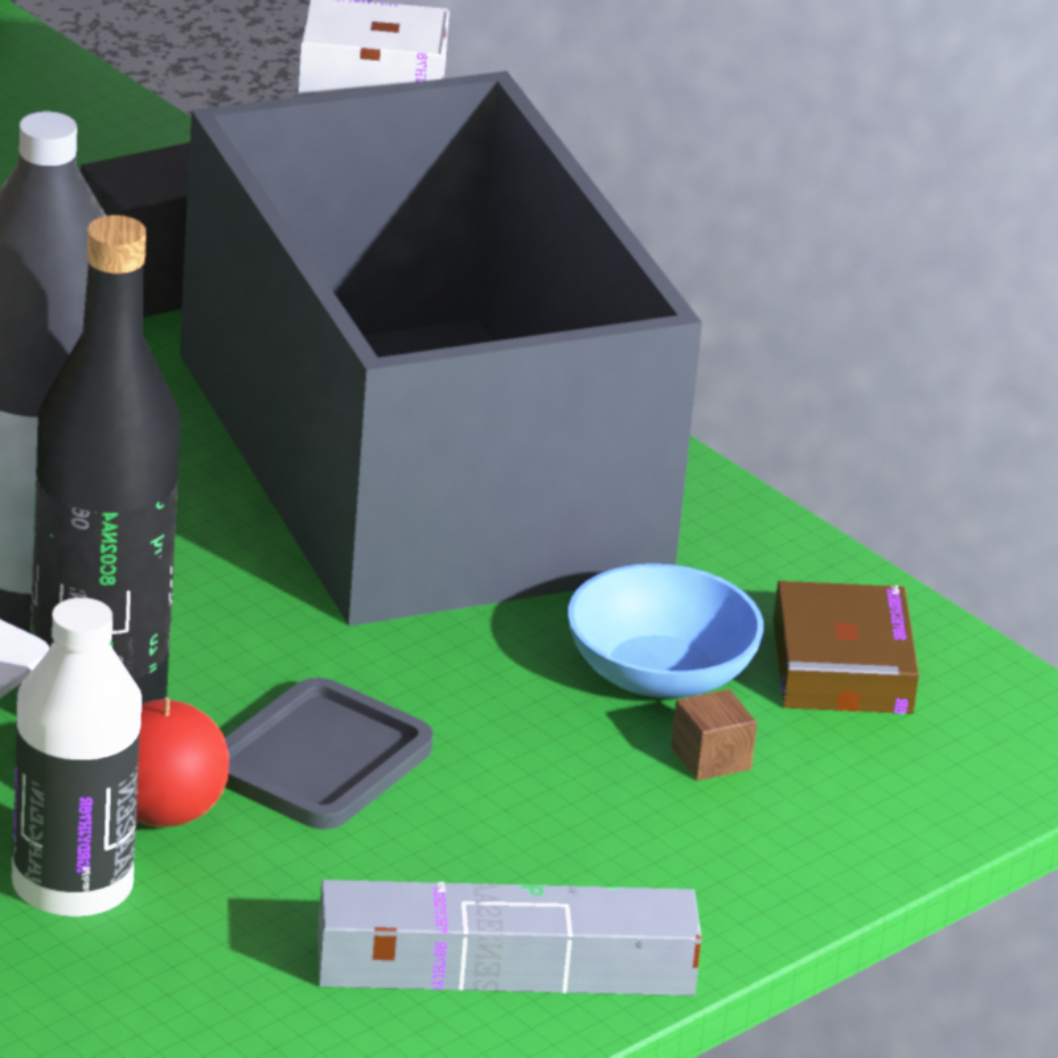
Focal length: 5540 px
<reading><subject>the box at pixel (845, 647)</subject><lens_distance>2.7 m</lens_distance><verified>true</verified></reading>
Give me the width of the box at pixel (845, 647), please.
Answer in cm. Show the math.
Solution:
Depth ≈ 270.0 cm (given)
Edge pixels: (776, 644), (914, 650)
Span in the image = sqrt((914 - 776)^2 + (650 - 644)^2) = 138 px
Real span = depth * span in the image / focal length = 270.0 * 138 / 5540 = 6.7 cm
